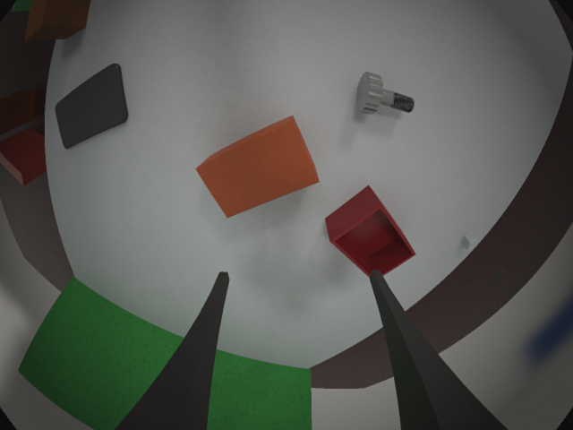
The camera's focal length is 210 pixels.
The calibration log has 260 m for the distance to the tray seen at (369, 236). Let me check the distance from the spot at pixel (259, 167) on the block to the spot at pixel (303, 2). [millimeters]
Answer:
Around 167mm.
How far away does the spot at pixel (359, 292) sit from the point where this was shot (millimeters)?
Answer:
Around 331mm.
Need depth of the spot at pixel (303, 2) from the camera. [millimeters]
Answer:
Around 127mm.
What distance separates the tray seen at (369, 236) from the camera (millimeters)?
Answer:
Roughly 262mm. The 260 m figure must have the wrong number or unit.
